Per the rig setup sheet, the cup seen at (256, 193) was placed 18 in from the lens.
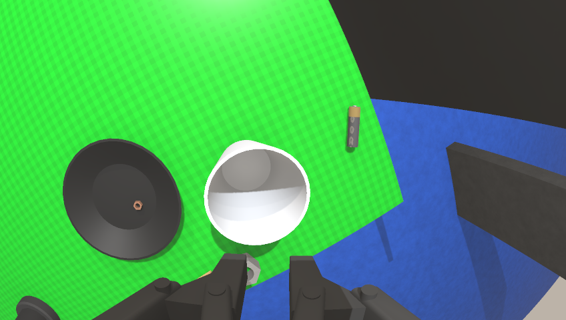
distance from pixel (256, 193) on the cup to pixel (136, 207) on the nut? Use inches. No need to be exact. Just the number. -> 8
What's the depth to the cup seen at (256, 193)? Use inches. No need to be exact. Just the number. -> 18
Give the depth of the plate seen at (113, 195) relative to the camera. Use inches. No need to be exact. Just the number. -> 17
